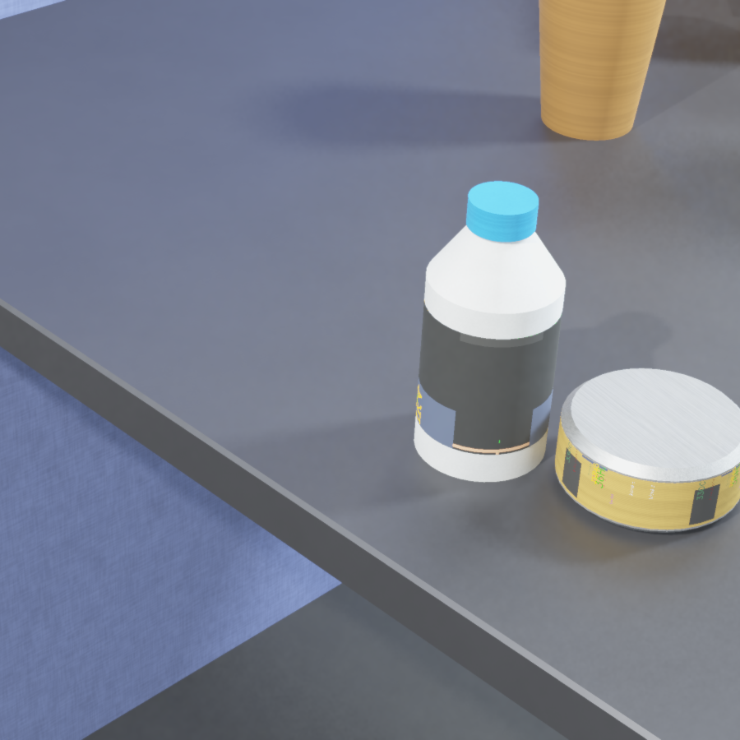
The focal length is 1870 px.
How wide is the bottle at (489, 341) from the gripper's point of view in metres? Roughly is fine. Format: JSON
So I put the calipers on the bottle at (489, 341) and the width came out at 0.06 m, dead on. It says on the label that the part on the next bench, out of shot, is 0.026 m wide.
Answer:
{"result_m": 0.06}
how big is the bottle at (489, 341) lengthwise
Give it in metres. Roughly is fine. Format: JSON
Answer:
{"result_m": 0.14}
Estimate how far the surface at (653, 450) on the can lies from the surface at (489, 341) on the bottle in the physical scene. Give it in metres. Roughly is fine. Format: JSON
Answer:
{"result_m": 0.09}
